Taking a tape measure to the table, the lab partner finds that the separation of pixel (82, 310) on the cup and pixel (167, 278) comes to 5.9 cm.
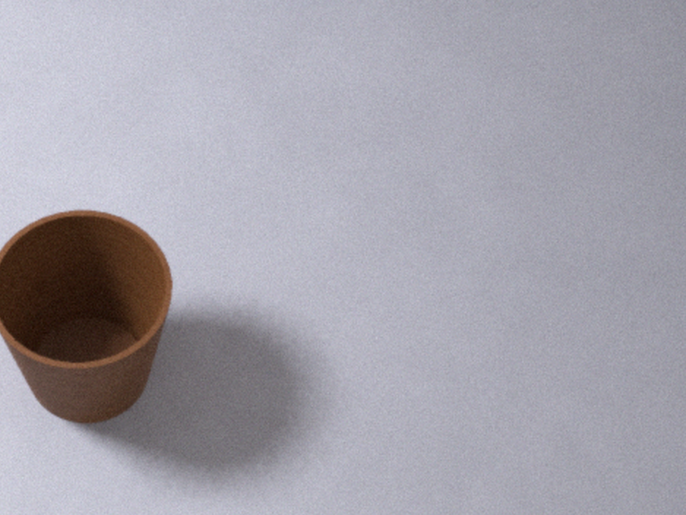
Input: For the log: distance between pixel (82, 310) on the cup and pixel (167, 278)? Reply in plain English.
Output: It's 5.9 cm, as stated.
